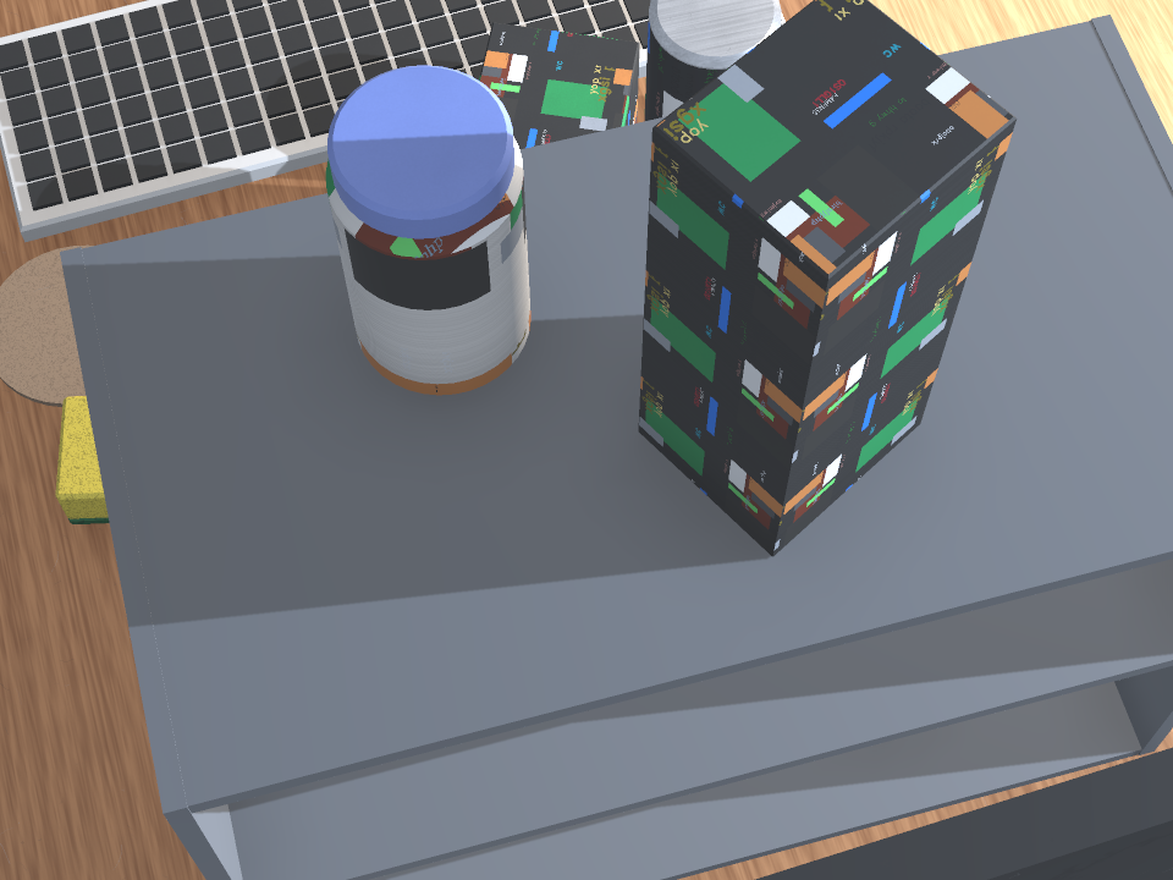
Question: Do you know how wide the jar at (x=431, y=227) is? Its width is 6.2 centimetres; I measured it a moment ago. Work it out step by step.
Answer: Actual span ≈ 6.2 cm (from the question)
So the width is 6.2 cm.
